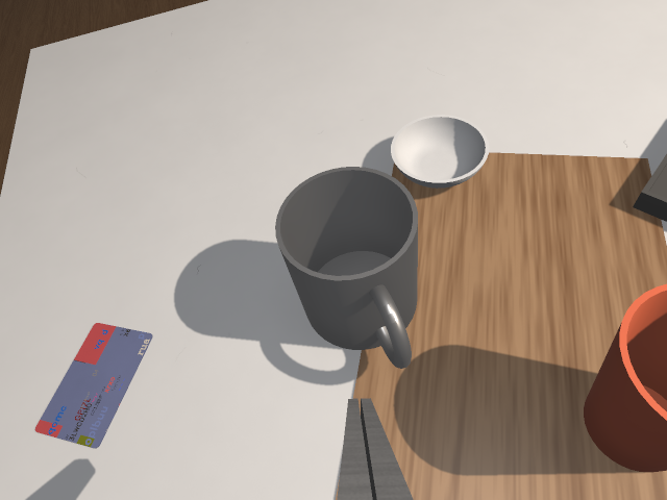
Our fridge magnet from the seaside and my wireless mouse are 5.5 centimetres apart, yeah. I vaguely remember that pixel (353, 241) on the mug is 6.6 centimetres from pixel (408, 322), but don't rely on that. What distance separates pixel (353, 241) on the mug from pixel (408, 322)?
7.5 centimetres
